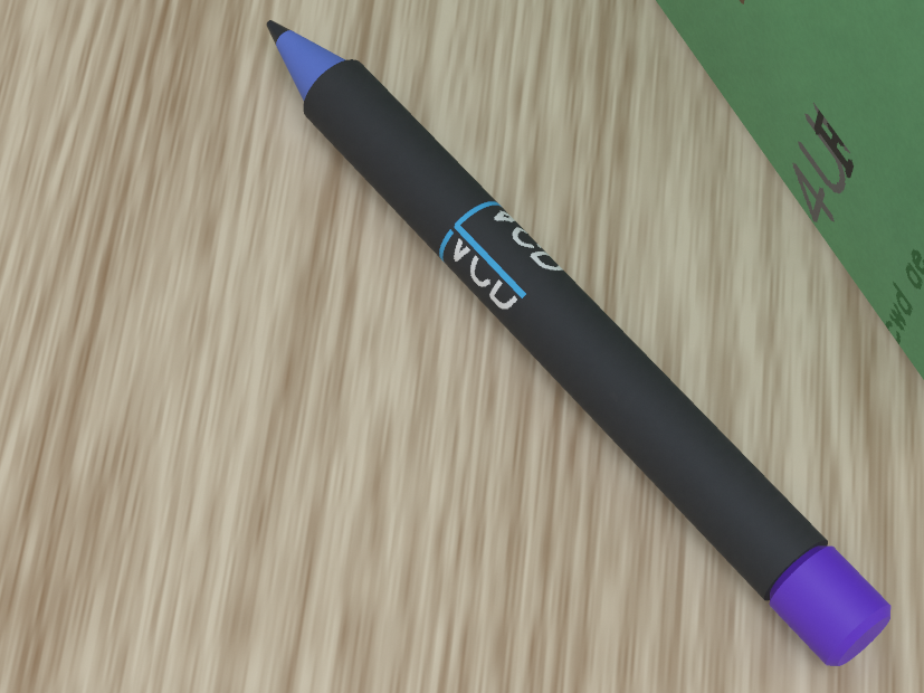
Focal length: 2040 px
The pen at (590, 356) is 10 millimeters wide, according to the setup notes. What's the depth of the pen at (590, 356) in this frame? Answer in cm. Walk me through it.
Real size = 1.0 cm, as given
Edge pixels: (539, 361), (597, 304)
Size in pixels = √((597 − 539)² + (361 − 304)²) = 81 px
Depth = focal length × real size / size in pixels = 2040 × 1.0 / 81 = 25.2 cm
